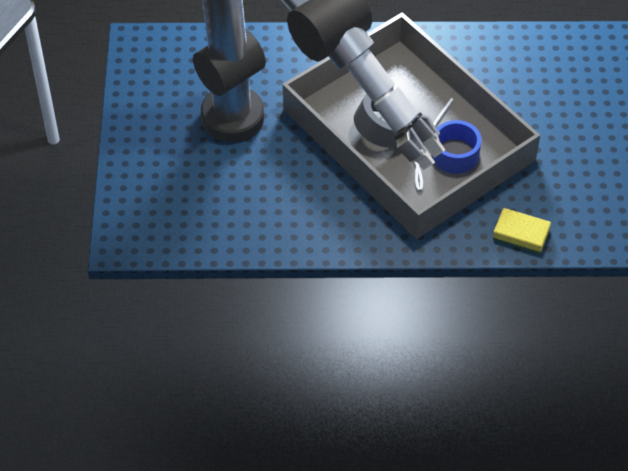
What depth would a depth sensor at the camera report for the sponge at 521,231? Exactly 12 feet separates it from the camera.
12 feet.
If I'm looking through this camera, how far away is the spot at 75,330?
Approx. 14.6 feet.
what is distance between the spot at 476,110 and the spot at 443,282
Approx. 2.5 feet.
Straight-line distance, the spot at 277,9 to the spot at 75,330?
Approx. 4.2 feet.
